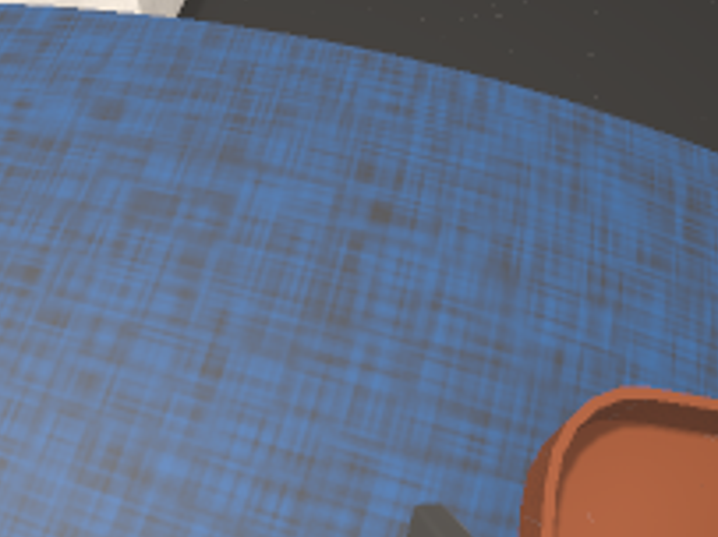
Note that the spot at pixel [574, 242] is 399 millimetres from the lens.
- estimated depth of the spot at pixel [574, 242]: 399 millimetres.
